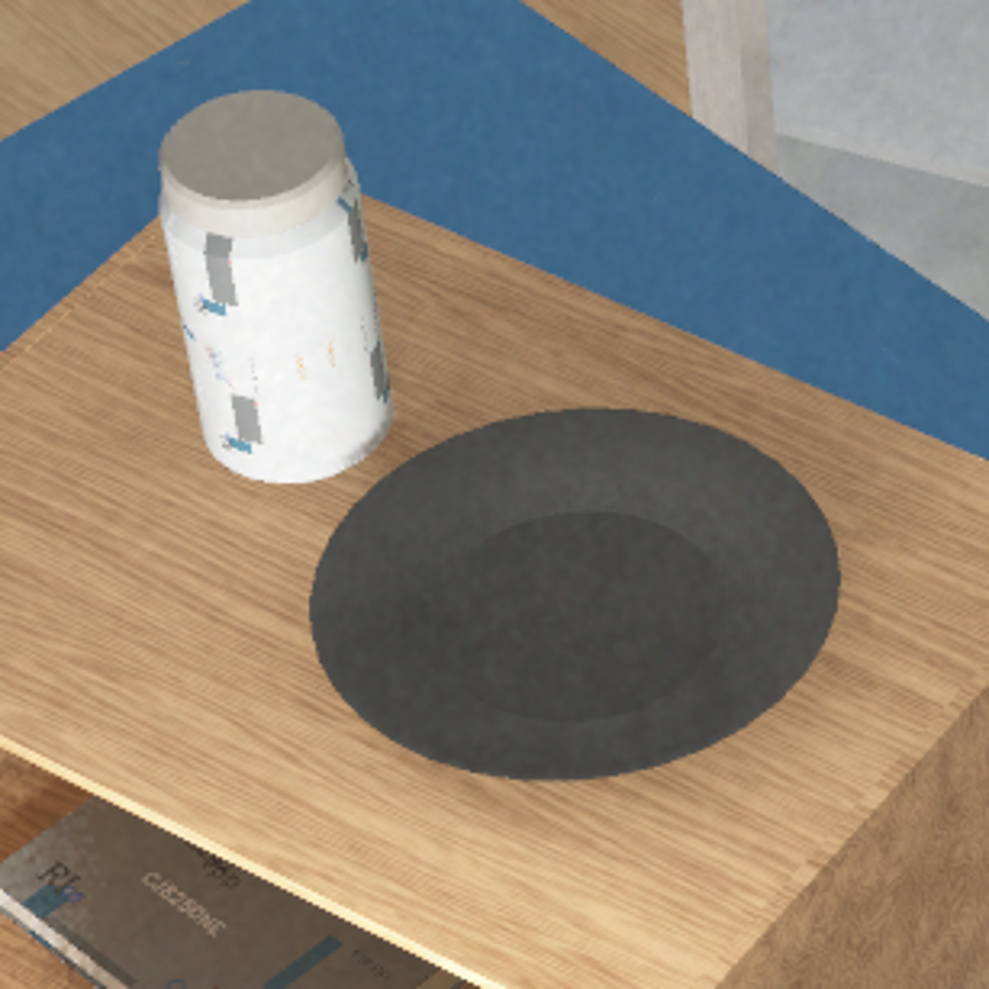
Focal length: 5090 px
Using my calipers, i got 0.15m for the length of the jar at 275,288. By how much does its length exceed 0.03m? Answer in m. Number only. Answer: 0.12
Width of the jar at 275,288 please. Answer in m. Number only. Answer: 0.07
